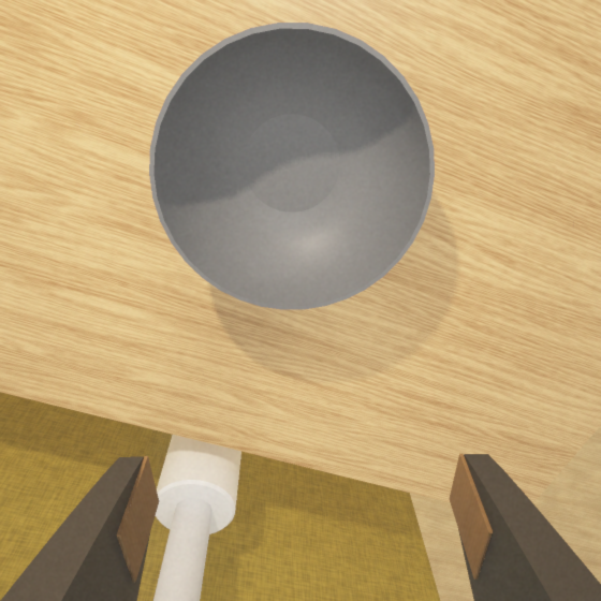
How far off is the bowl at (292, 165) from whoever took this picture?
36.1 cm.
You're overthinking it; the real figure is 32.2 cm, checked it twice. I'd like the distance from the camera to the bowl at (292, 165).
32.2 cm.
